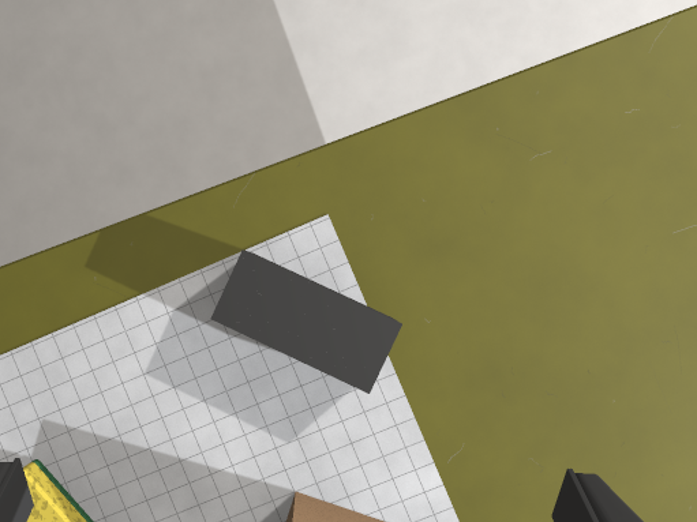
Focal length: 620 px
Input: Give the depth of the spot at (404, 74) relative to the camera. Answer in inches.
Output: 42.8
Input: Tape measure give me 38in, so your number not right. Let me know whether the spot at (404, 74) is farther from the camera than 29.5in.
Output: Yes
